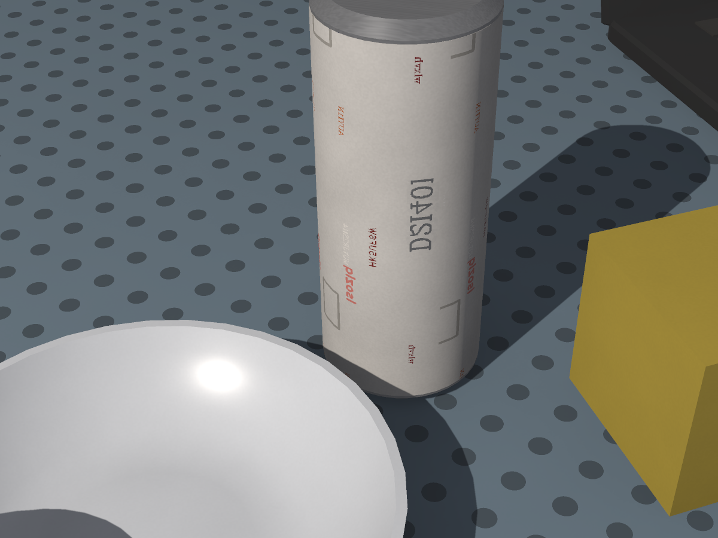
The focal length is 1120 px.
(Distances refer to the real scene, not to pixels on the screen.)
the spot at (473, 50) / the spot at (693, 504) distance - 5.8 in.
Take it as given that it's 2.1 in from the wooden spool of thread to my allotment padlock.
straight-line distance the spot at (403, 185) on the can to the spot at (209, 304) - 4.8 in.
